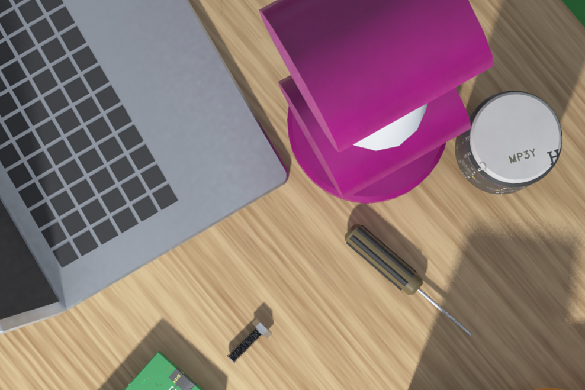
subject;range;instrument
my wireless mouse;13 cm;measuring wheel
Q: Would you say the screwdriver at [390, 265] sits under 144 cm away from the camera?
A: No.
